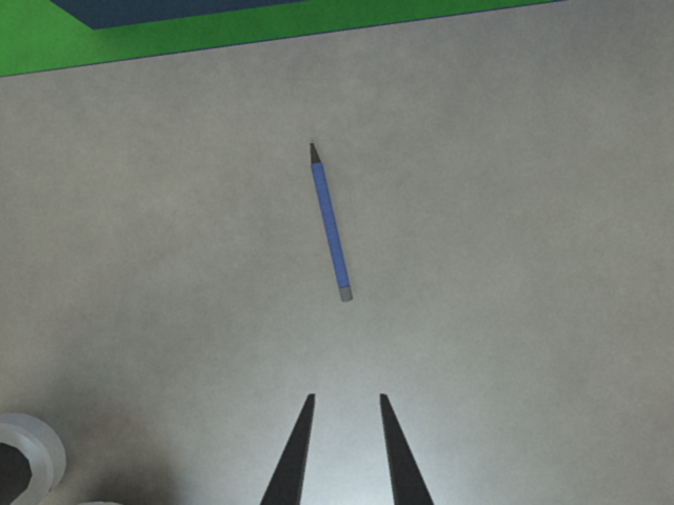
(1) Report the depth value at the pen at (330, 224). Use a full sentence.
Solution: The range from the camera to the pen at (330, 224) is 0.346 metres.
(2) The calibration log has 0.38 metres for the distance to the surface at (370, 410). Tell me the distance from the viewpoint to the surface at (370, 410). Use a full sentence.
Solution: The camera is separated from the surface at (370, 410) by 0.38 metres.
